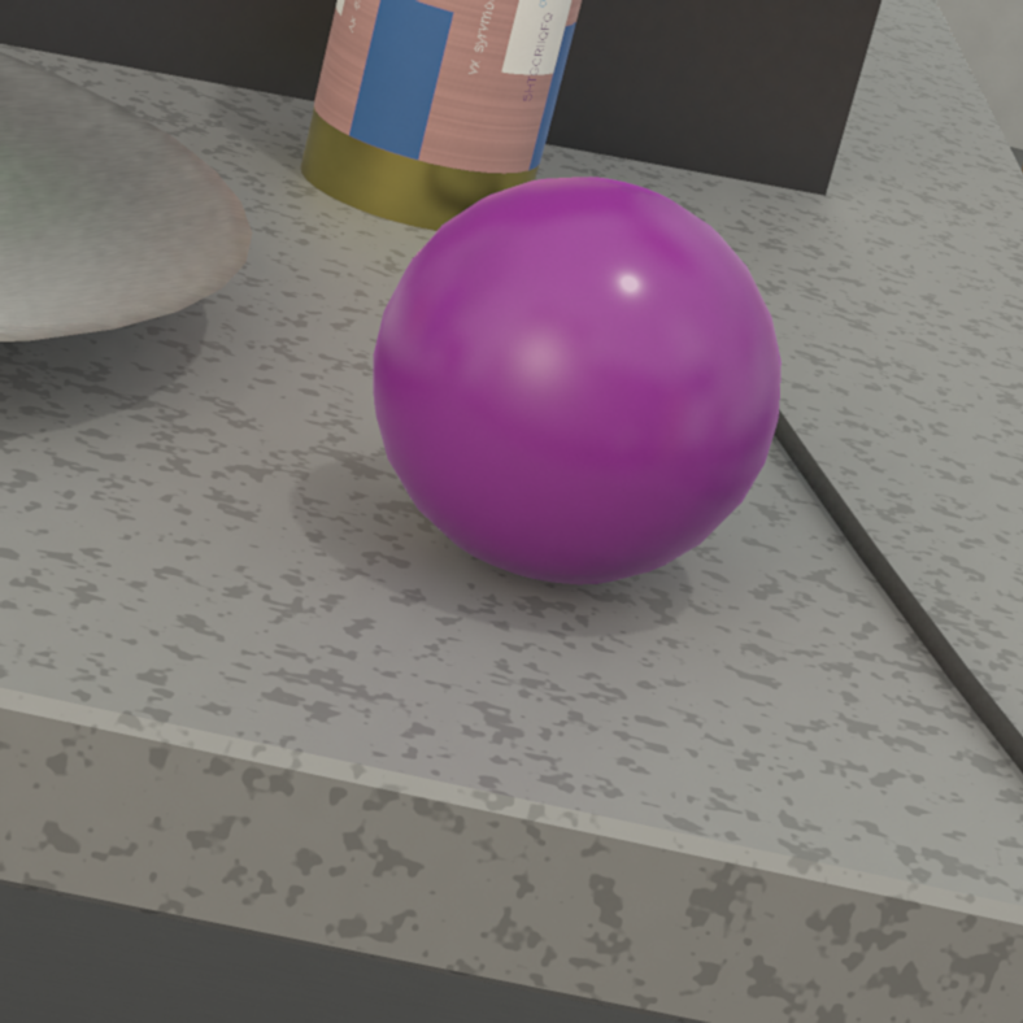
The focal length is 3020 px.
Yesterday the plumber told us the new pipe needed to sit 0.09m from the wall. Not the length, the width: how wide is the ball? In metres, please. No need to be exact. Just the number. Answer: 0.06
